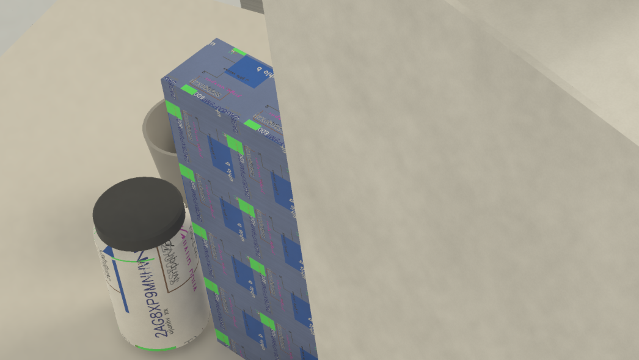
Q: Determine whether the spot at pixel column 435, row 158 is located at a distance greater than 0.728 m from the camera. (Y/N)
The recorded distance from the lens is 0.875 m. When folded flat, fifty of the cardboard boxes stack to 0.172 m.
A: Y
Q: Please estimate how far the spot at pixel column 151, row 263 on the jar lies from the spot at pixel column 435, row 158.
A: 0.57 m
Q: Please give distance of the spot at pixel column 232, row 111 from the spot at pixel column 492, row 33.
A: 0.499 m
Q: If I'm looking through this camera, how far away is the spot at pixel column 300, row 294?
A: 1.326 m
